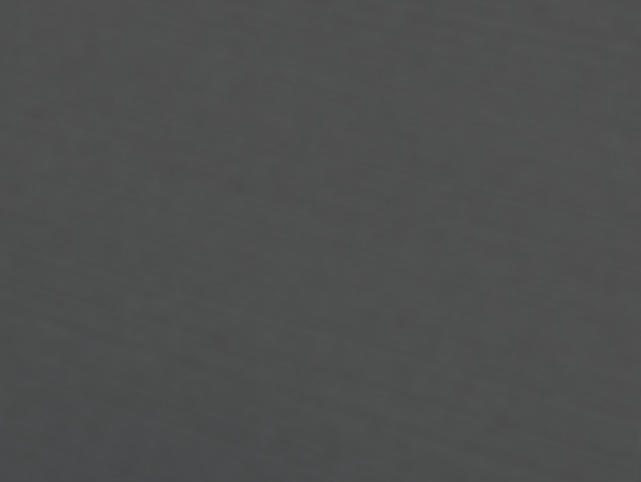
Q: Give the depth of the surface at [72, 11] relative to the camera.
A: About 39.5 cm
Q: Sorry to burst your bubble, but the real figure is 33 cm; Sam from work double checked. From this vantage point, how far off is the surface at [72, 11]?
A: 33 cm
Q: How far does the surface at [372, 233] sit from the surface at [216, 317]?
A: About 3.7 cm
